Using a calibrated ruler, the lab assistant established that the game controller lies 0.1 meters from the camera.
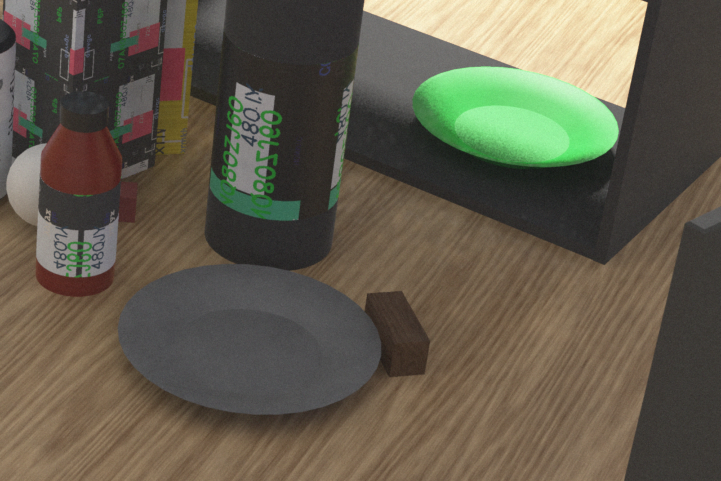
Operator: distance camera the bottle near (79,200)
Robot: Approximately 1.281 meters.
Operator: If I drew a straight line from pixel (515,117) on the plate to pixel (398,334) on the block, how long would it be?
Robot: Approximately 0.347 meters.
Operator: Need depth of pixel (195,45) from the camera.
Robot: Approximately 1.624 meters.
